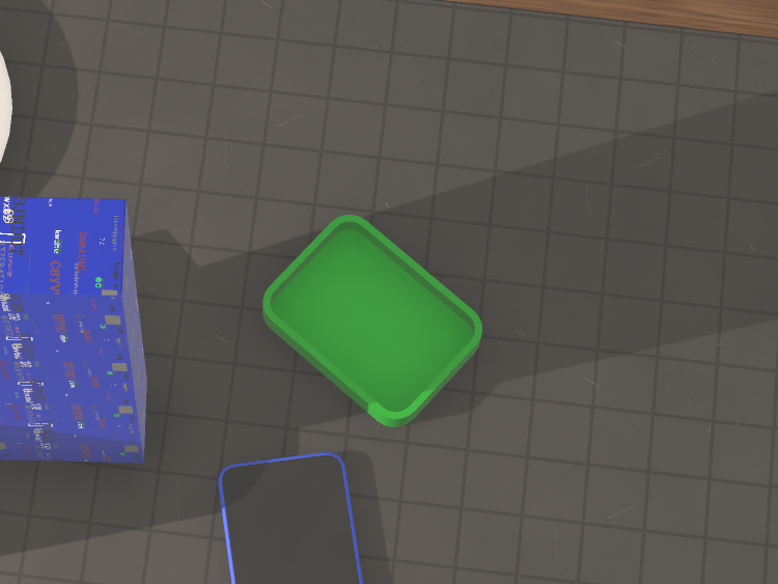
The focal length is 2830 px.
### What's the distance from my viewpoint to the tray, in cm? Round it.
169 cm

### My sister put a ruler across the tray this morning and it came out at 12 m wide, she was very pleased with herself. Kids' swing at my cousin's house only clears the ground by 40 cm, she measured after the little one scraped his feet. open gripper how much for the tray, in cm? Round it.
I think there's been a mix-up: it looks like 12 cm, not 12 m.

